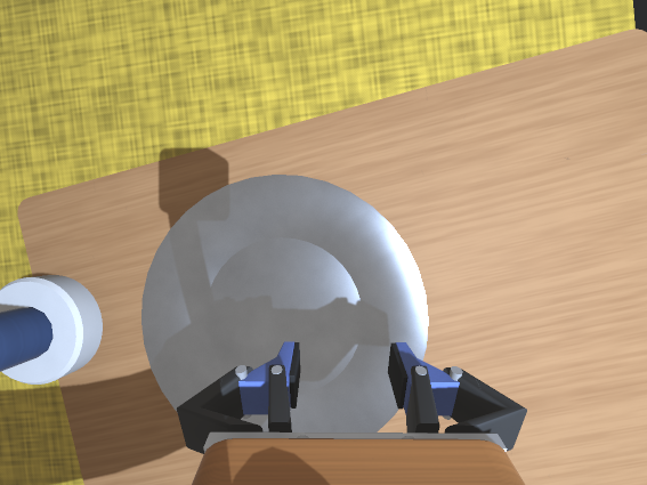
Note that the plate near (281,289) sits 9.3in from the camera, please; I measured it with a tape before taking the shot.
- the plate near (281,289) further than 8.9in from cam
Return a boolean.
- true
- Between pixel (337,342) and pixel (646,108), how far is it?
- Straight line: 12.9in.
